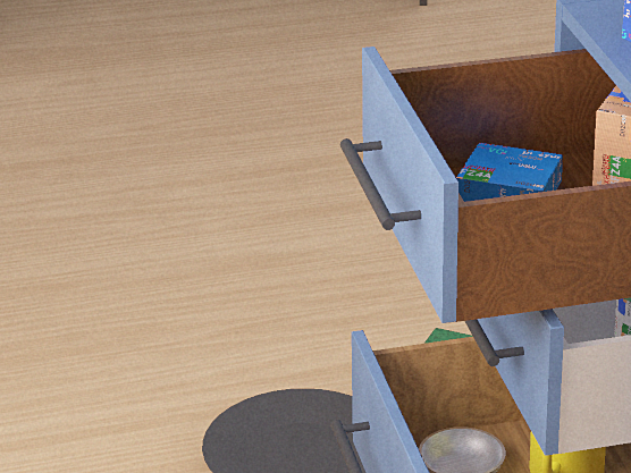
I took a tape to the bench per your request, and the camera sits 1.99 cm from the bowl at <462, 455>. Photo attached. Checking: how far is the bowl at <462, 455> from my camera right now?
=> That 1.99 cm doesn't fit this picture. I'd estimate 1.99 meters.
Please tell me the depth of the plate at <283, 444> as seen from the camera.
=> 2.3 meters
